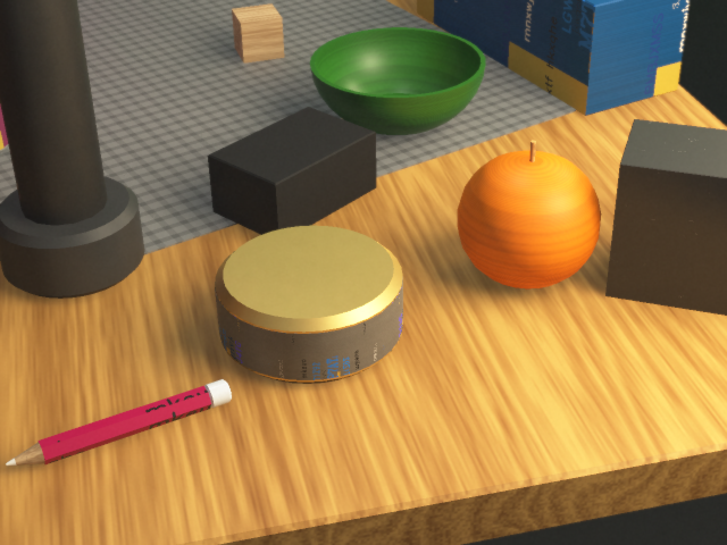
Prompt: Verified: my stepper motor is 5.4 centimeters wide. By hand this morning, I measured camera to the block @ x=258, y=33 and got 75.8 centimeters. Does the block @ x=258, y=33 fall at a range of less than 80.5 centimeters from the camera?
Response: Yes.

